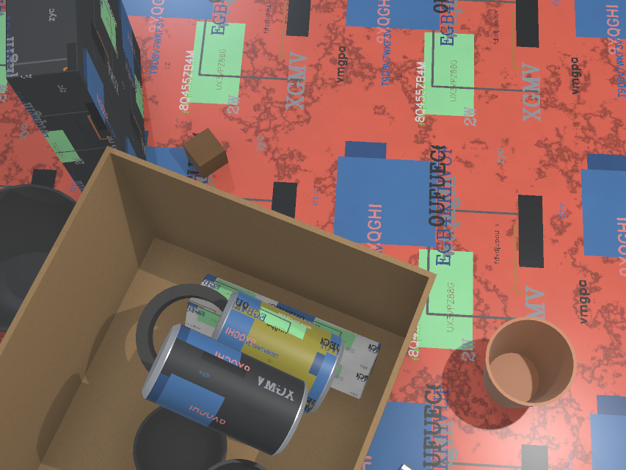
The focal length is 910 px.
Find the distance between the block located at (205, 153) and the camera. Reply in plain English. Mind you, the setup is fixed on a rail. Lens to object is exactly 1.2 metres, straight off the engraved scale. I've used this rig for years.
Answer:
Seen from the camera, the block located at (205, 153) lies at a depth of 1.2 metres.
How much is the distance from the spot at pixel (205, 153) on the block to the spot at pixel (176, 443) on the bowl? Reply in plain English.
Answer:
Measured point to point, the spot at pixel (205, 153) on the block and the spot at pixel (176, 443) on the bowl are 0.37 metres apart.
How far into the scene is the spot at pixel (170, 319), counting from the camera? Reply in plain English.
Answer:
The distance between the lens and the spot at pixel (170, 319) is 1.16 metres.
